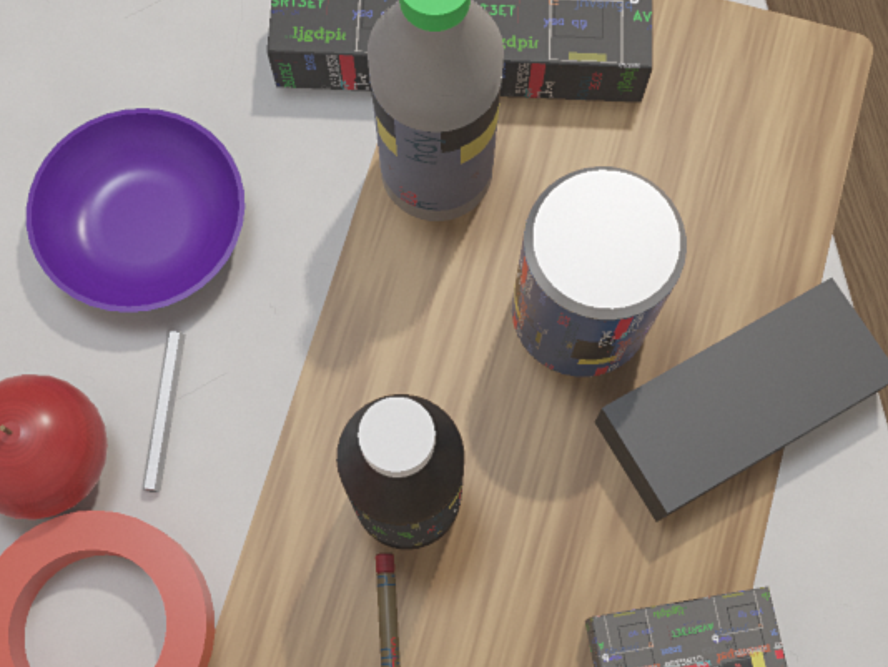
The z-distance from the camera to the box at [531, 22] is 66 cm.
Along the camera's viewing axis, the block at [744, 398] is 61.5 cm out.
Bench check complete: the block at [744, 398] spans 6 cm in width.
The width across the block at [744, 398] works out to 6 cm.
